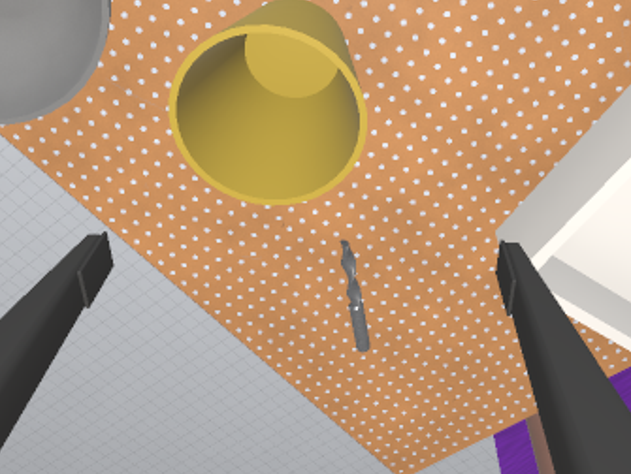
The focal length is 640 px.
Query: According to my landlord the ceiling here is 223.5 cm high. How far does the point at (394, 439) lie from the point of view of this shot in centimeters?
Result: approx. 49.1 cm
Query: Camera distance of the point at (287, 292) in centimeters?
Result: approx. 42 cm
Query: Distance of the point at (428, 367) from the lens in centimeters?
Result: approx. 44.8 cm
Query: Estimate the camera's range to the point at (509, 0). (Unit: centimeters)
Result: approx. 30.2 cm
